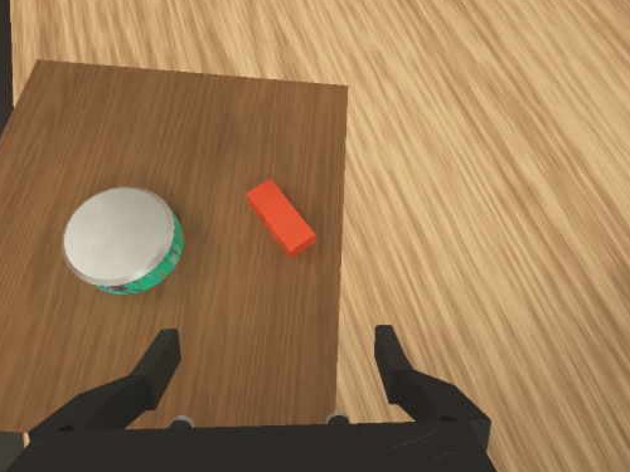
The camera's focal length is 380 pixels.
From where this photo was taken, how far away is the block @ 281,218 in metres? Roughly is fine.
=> About 0.32 meters
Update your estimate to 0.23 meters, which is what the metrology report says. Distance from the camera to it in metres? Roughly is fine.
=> 0.23 meters
